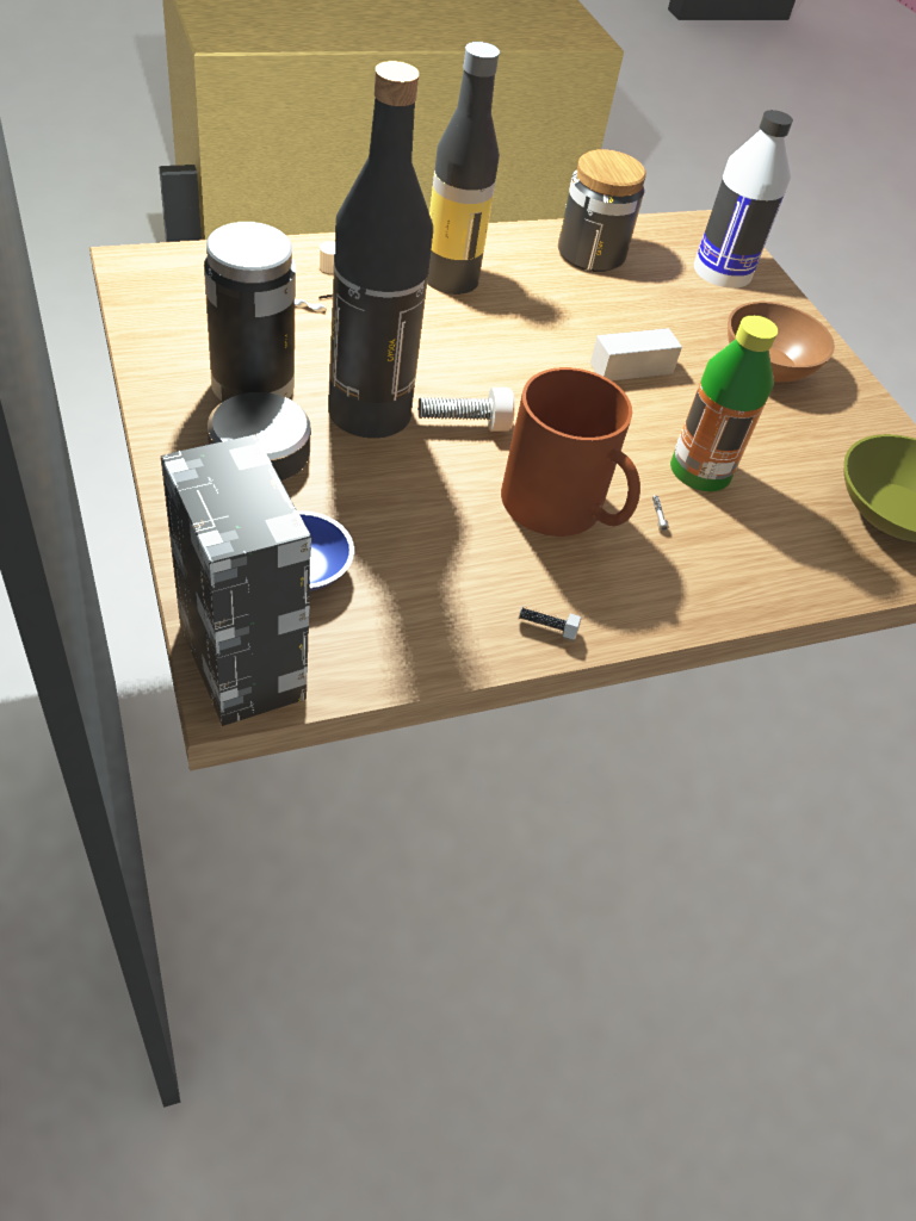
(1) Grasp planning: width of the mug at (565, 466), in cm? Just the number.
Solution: 10.3
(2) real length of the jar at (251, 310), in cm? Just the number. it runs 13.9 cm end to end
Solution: 13.9
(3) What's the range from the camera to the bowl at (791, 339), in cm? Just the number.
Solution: 111.1
